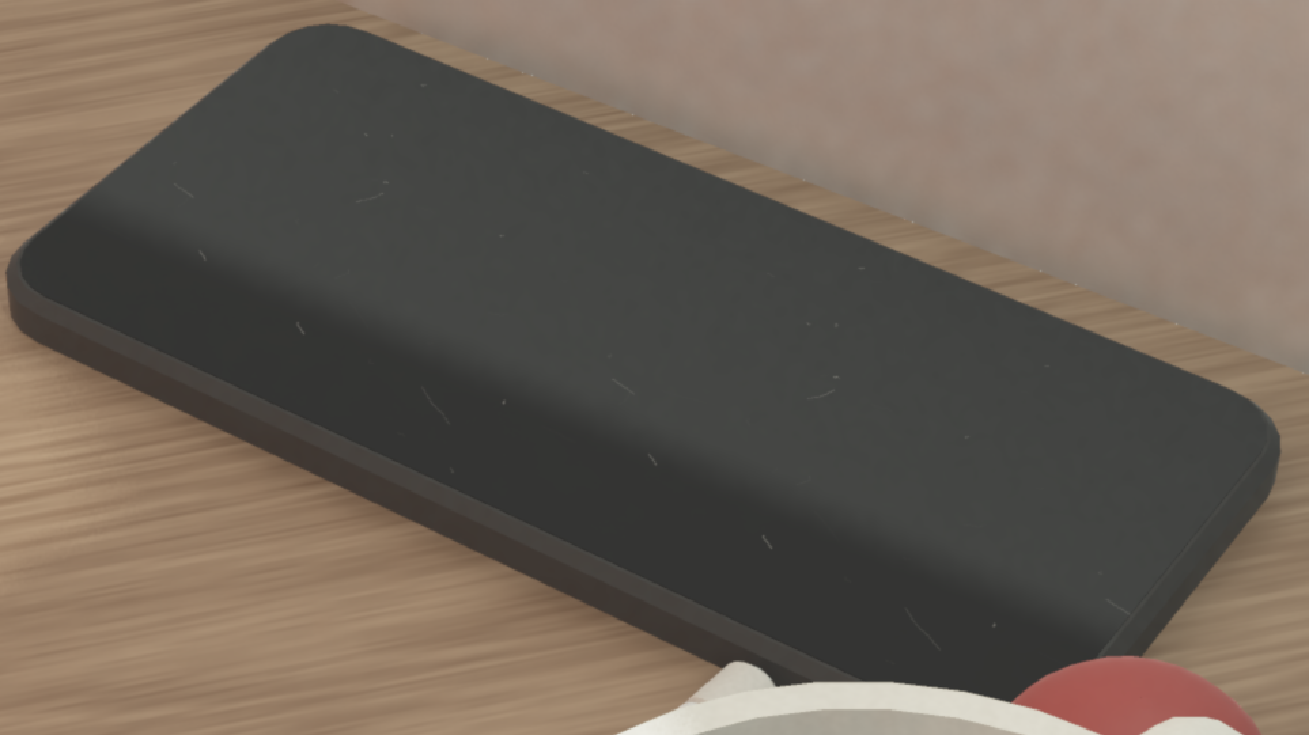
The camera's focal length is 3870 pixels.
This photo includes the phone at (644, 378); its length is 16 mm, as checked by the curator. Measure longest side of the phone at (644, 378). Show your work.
16 mm can't be right, so I'll go by the picture.
Depth ≈ 49.3 cm
Edge pixels: (112, 171), (1176, 611)
Span in pixels = √((1176 - 112)² + (611 - 171)²) = 1151 px
True span = depth · span in pixels / focal length = 49.3 · 1151 / 3870 = 14.7 cm
